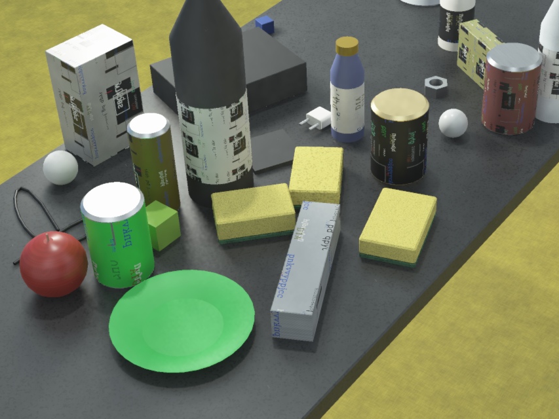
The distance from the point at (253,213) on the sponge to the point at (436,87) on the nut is 0.4 m.
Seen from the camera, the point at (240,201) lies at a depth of 1.35 m.
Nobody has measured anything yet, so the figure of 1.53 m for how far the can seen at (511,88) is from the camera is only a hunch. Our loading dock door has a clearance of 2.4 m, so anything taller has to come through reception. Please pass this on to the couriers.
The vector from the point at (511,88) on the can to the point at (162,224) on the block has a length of 0.51 m.
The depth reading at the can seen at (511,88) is 1.44 m.
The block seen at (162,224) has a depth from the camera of 1.32 m.
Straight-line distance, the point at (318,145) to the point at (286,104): 0.12 m.
